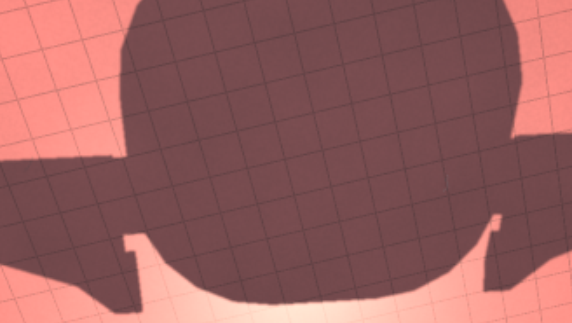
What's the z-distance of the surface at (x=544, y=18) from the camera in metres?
I'd estimate 0.094 metres.
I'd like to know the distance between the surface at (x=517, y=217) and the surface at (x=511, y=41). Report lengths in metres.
It's about 0.039 metres.
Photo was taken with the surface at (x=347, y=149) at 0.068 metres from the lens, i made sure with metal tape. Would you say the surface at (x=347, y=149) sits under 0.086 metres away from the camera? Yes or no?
Yes.
